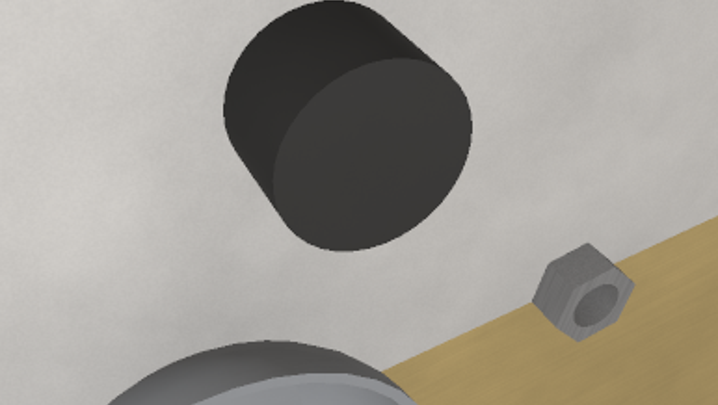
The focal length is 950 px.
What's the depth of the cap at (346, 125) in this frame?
~191 mm
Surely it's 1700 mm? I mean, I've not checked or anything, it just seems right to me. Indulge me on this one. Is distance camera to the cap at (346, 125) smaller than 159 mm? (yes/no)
no
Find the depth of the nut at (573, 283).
~286 mm
